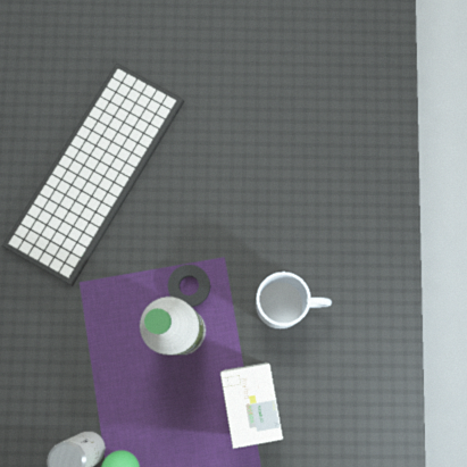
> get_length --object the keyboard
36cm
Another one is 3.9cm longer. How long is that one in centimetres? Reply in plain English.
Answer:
That would be 39.9cm.
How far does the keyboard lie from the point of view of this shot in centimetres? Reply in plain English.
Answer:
It's 111cm away.
